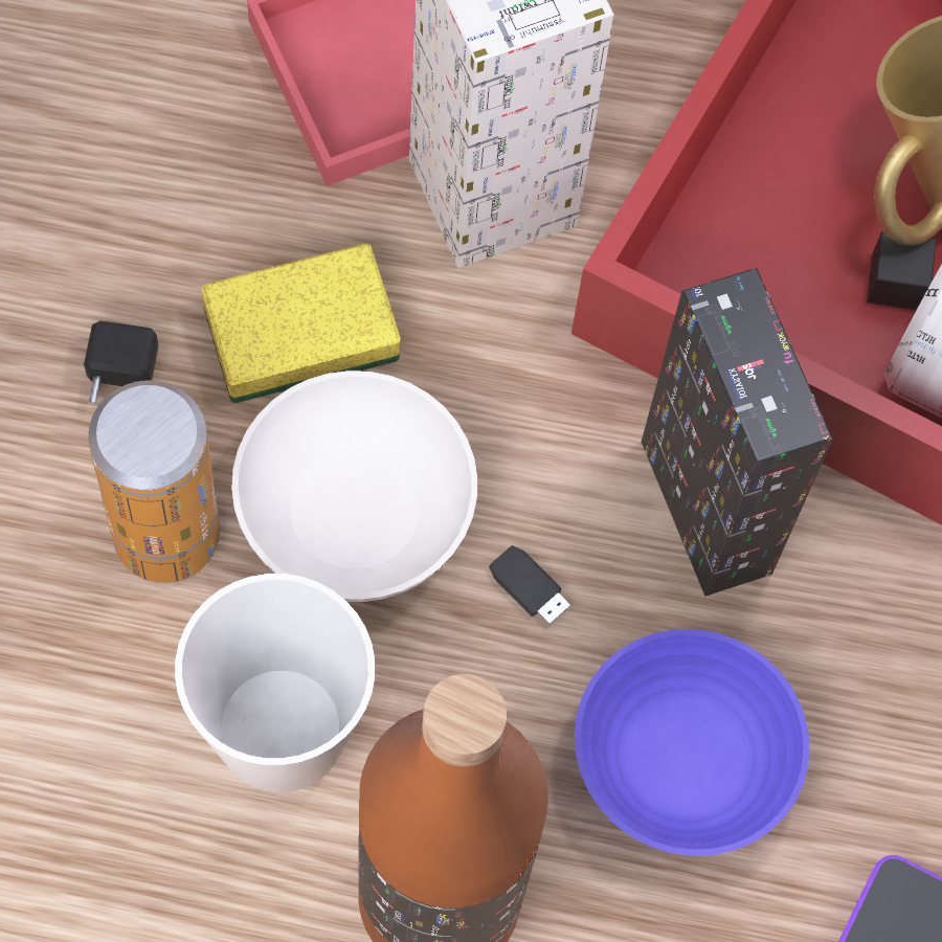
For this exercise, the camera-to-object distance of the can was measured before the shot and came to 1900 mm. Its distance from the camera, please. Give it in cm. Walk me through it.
Depth = 190.0 cm (given)
So the depth is 190.0 cm.
